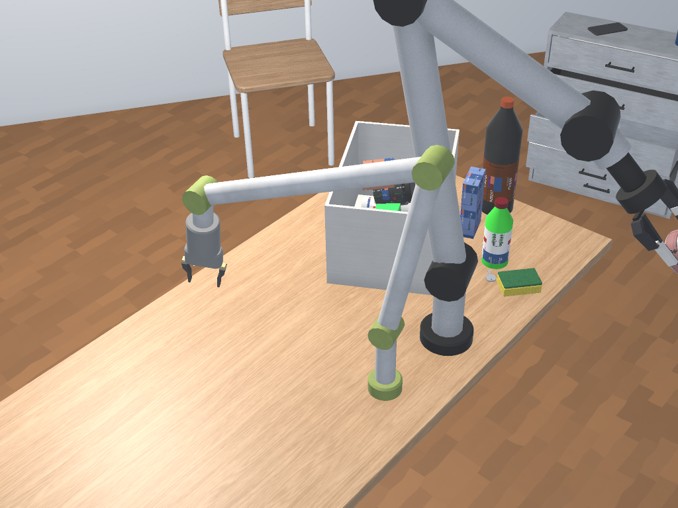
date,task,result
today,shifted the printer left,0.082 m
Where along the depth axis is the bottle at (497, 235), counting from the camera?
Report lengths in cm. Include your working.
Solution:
Real size ≈ 6.2 cm
Opposite edges: (484, 231), (511, 234)
Size in pixels = √((511 − 484)² + (234 − 231)²) = 27 px
Focal length ≈ 900 px
Depth = focal length × real size ÷ size in pixels = 900 × 6.2 ÷ 27 = 206.7 cm
